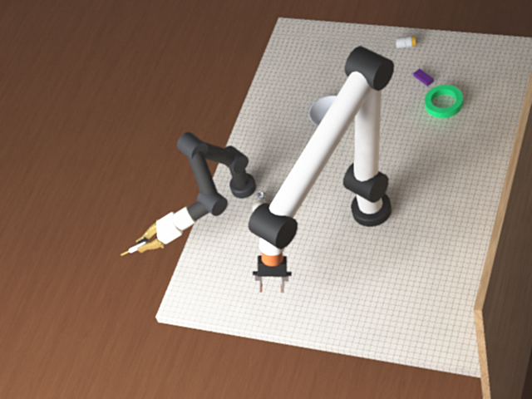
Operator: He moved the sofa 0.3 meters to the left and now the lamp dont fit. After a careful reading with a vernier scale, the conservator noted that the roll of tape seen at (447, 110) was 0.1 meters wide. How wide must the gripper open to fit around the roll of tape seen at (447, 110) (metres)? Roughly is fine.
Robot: 0.1 meters
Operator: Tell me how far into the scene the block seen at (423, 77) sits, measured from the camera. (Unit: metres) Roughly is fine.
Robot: 3.4 meters
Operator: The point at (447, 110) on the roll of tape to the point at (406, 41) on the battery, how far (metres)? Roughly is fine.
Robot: 0.3 meters
